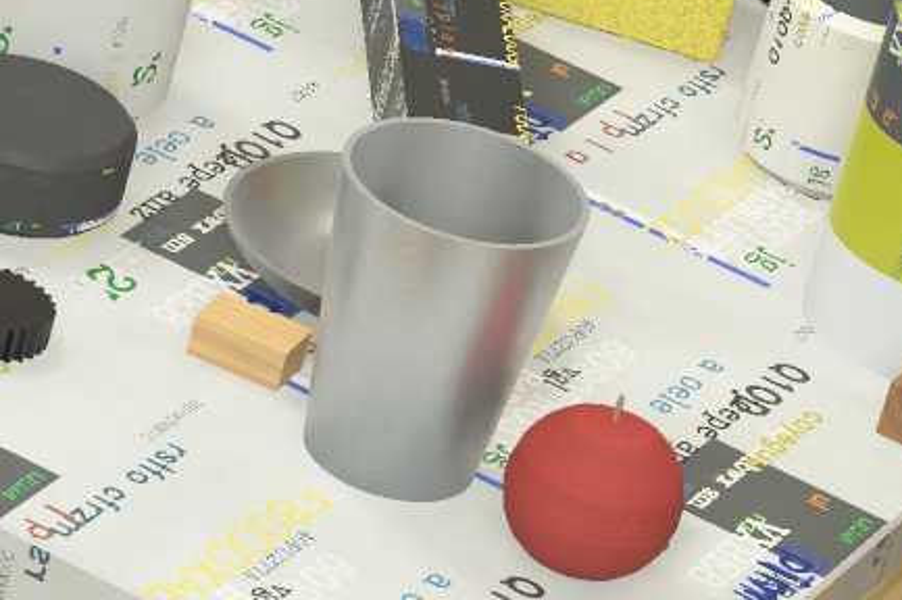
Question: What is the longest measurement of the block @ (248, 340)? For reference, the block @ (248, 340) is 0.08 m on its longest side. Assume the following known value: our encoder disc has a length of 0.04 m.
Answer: 0.08 m

